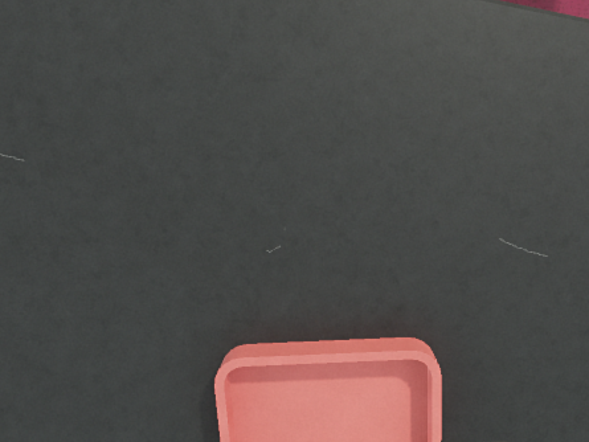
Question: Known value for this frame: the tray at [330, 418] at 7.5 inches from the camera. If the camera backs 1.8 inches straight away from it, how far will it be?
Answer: 9.3 inches

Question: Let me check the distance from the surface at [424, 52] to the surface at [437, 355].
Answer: about 4.2 inches

